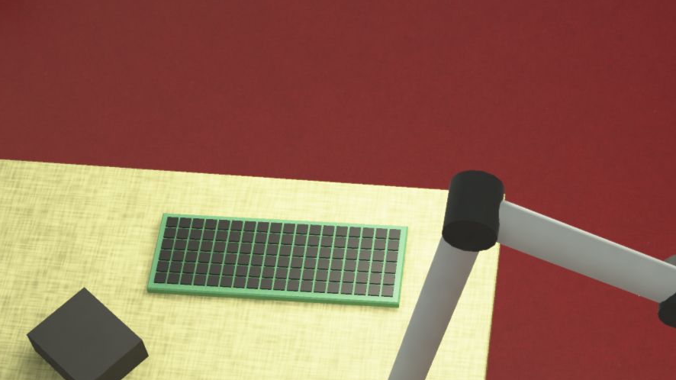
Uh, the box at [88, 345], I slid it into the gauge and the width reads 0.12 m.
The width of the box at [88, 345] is 0.12 m.
